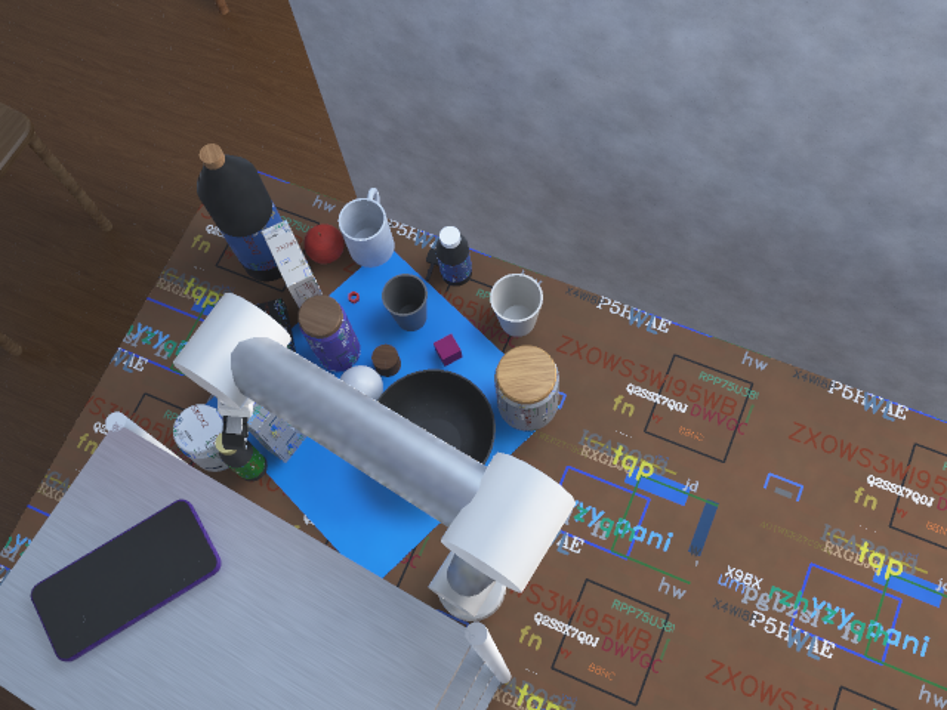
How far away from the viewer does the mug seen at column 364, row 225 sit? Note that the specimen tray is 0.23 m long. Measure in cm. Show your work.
Real size ≈ 10.7 cm
Opposite edges: (355, 199), (377, 265)
Size in pixels = √((377 − 355)² + (265 − 199)²) = 70 px
Focal length ≈ 1040 px
Distance from the camera = focal length × real size / size in pixels = 1040 × 10.7 / 70 = 159.0 cm
